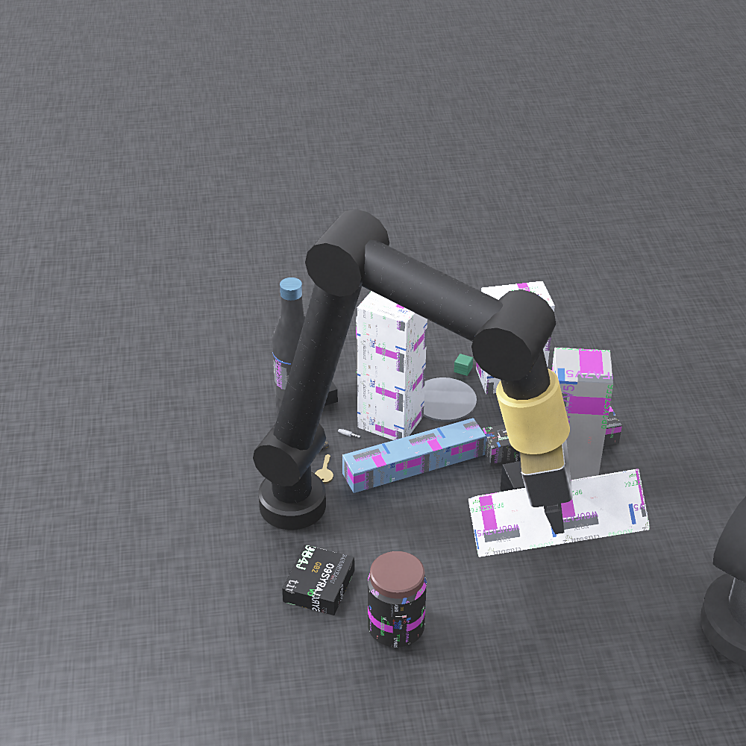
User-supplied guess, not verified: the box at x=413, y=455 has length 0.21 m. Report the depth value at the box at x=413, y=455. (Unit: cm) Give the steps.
Physical size ≈ 20.7 cm
Edges: (344, 475), (484, 434)
Size in pixels = √((484 - 344)² + (475 - 434)²) = 146 px
Focal length ≈ 1300 px
Depth = focal length · physical size / size in pixels = 1300 · 20.7 / 146 = 184.3 cm
